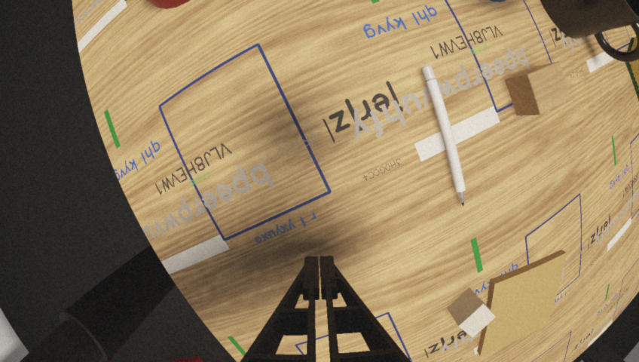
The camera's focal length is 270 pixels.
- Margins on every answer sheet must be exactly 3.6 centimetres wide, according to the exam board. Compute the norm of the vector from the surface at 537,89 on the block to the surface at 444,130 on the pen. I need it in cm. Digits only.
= 7.8
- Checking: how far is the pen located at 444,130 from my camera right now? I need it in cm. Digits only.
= 15.9
